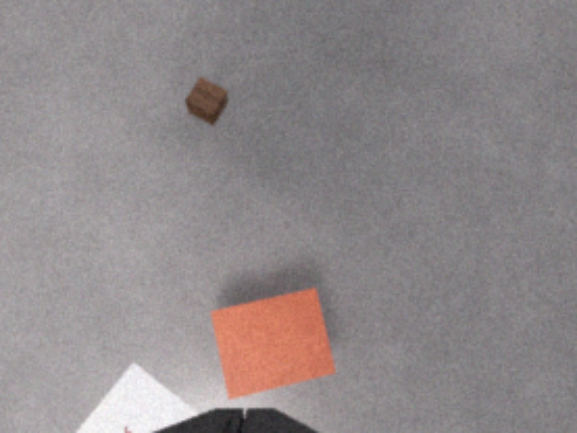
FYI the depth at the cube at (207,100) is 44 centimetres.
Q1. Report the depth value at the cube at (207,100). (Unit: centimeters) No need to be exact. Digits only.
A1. 44

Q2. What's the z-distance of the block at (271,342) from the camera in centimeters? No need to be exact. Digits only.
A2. 36

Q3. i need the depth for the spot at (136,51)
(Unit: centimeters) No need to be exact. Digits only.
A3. 47

